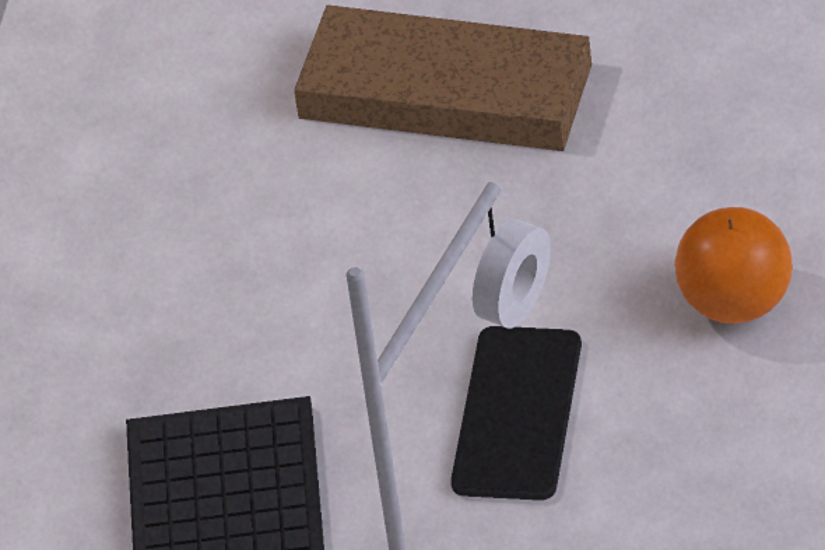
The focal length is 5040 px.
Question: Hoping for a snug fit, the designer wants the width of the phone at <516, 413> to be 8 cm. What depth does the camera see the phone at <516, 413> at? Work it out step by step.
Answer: Actual span: about 7.3 cm
Edge pixels: (466, 404), (567, 421)
Span in pixels = sqrt((567 - 466)^2 + (421 - 404)^2) = 102 px
Distance from the camera = focal length * actual span / span in pixels = 5040 * 7.3 / 102 = 360.7 cm
